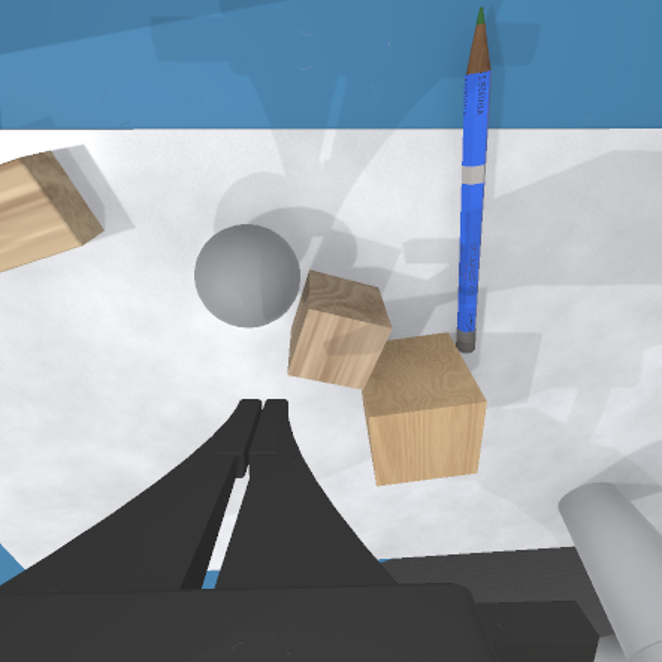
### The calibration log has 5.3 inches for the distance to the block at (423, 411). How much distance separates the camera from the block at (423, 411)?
5.3 inches

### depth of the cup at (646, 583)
about 7.9 inches

